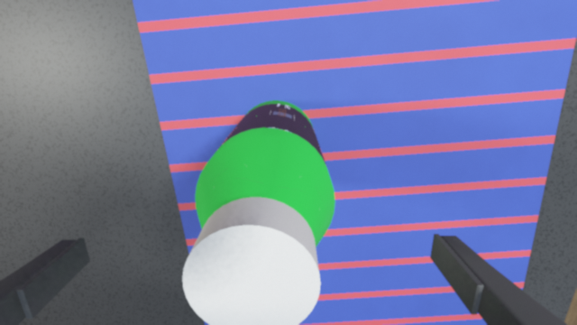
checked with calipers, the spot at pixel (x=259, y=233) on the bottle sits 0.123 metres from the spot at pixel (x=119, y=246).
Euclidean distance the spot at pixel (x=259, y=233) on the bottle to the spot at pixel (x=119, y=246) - 0.123 metres.
